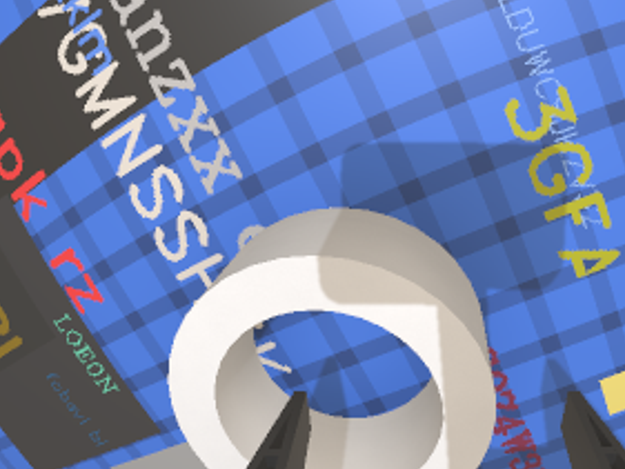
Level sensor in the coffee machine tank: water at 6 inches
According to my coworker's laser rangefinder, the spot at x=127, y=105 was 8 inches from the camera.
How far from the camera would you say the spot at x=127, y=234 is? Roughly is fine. about 9 inches
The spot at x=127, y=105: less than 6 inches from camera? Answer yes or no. no
